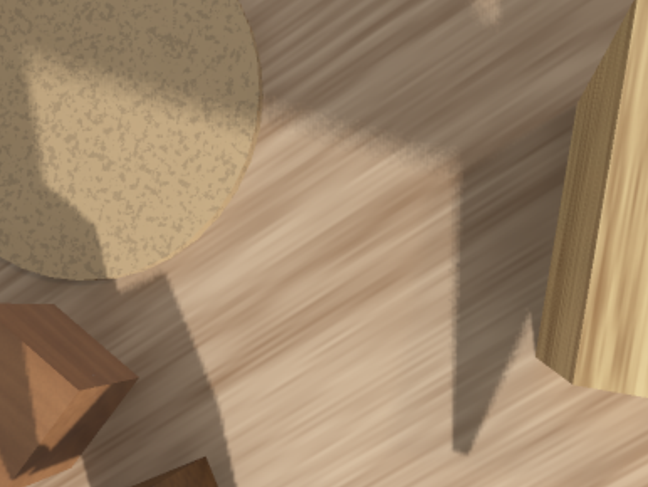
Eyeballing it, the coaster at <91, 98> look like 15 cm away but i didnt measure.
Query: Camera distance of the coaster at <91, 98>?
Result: About 21 cm
